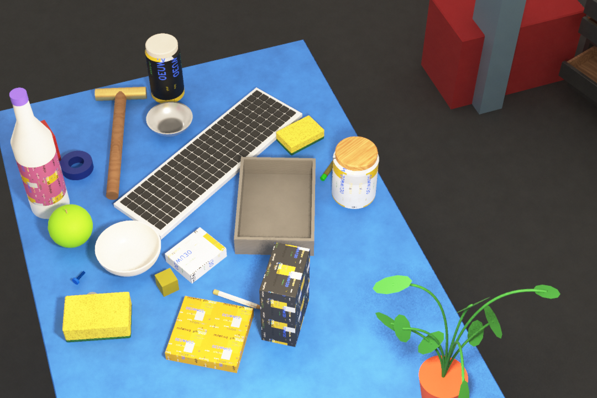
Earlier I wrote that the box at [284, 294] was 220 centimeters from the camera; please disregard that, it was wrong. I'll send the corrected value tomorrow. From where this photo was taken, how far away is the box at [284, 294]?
about 160 centimeters
